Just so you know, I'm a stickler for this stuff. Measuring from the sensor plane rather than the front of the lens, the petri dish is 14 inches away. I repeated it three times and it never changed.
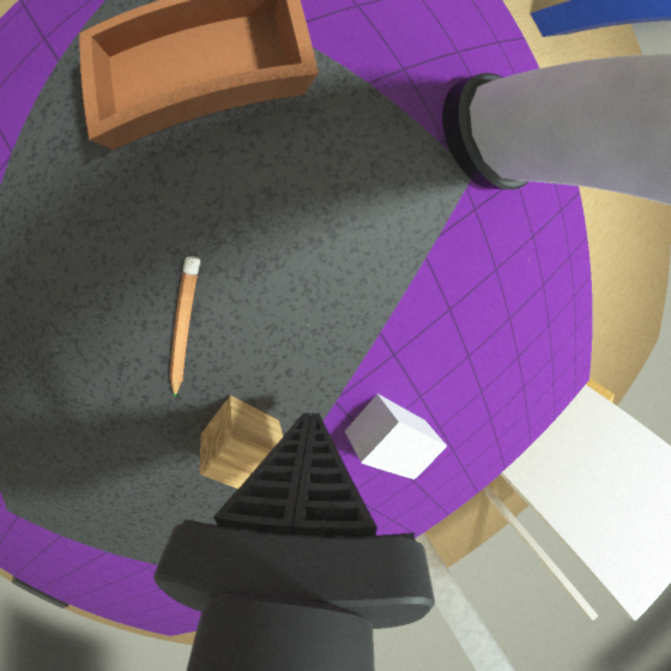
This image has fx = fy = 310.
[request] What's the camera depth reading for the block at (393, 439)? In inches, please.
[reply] 8.2 inches.
